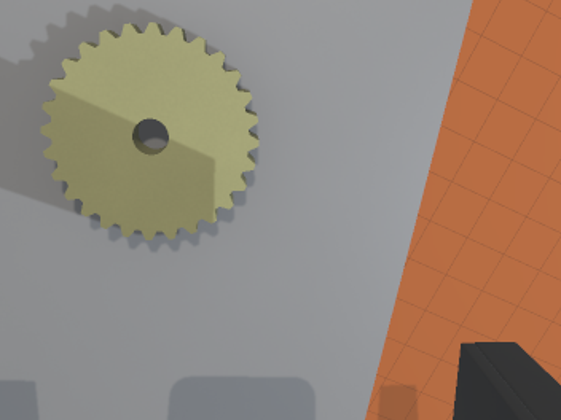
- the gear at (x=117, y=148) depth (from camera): 15.3 centimetres.
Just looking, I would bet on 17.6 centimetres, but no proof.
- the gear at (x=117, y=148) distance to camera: 15.3 centimetres.
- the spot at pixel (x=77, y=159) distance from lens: 15.3 centimetres.
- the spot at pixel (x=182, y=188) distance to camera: 15.6 centimetres.
